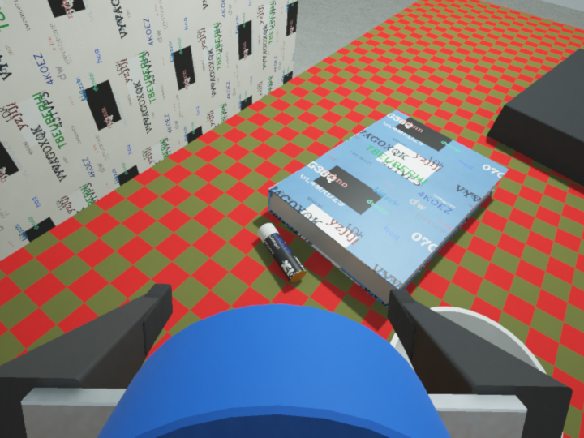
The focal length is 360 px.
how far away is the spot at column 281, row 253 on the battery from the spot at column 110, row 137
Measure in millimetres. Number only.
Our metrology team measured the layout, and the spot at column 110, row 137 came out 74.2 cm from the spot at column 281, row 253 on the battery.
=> 742
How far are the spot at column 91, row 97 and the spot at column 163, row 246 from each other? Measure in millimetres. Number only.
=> 623
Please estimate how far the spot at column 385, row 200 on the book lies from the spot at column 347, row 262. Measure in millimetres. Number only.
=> 79
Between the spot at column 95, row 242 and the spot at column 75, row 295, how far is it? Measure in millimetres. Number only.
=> 58
